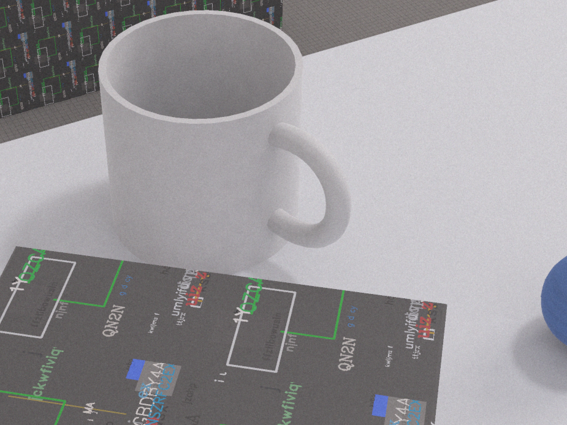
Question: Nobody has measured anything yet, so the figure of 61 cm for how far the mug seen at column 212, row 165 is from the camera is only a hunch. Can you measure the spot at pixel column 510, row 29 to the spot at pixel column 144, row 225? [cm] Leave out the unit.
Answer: 25.9

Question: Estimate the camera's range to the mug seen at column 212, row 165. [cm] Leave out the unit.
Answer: 46.4

